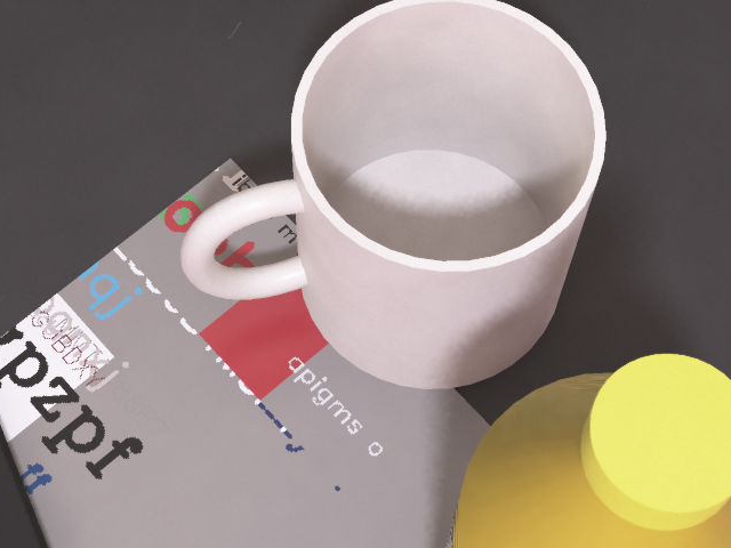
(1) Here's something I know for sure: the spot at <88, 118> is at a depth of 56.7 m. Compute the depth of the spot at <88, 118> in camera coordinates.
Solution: I think there's been a mix-up: it looks like 56.7 cm, not 56.7 m.
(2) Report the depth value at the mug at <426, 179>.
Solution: About 55.4 cm.
